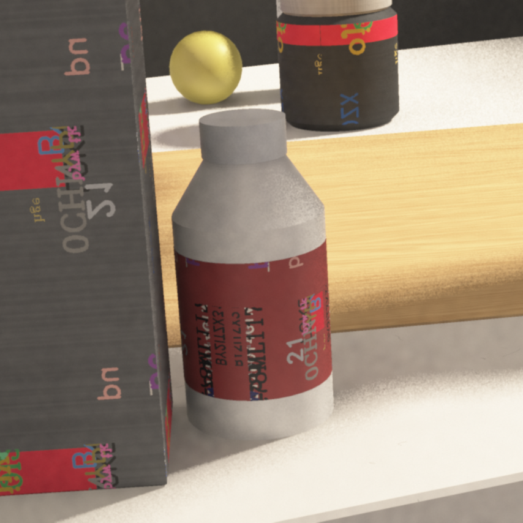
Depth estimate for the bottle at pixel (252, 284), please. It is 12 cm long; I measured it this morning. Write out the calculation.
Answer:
True size ≈ 12.0 cm (your figure)
Opposite edges: (240, 109), (263, 439)
Size in pixels = √((263 - 240)² + (439 - 109)²) = 331 px
Focal length ≈ 1380 px
Distance = focal length · true size / size in pixels = 1380 · 12.0 / 331 = 50.0 cm
